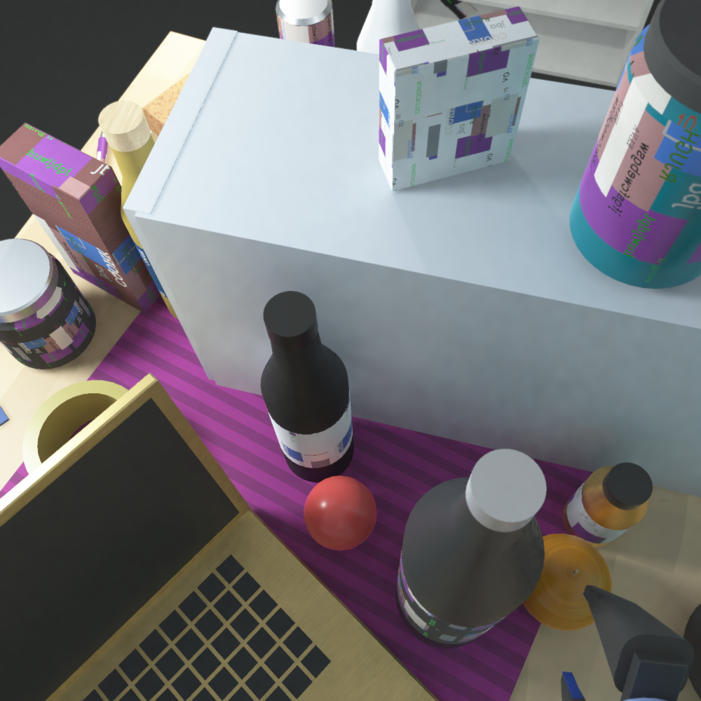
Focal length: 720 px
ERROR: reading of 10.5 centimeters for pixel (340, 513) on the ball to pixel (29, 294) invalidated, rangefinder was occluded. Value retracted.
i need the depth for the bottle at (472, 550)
That's 33.4 centimeters.
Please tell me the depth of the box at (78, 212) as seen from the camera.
55 centimeters, roughly.
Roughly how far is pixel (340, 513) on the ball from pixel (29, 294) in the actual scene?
They're about 30.4 centimeters apart.
